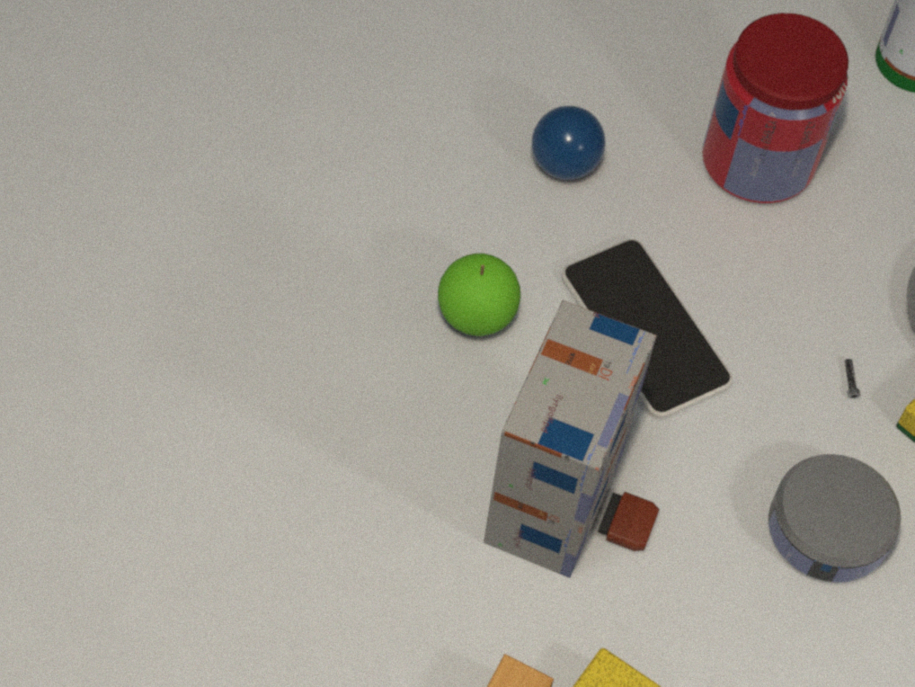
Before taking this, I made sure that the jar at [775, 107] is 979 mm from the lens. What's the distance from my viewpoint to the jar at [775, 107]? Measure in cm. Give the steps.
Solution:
Distance ≈ 97.9 cm, as given
So the depth is 97.9 cm.
